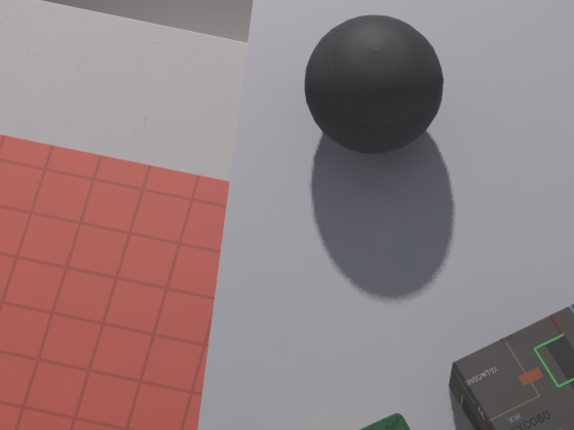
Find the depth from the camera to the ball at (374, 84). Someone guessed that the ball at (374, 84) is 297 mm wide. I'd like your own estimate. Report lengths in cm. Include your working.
Actual span: about 6.6 cm
Edge pixels: (312, 115), (436, 53)
Span in the image = sqrt((436 - 312)^2 + (115 - 53)^2) = 139 px
Focal length: about 2280 px
Depth = focal length * actual span / span in the image = 2280 * 6.6 / 139 = 108.3 cm
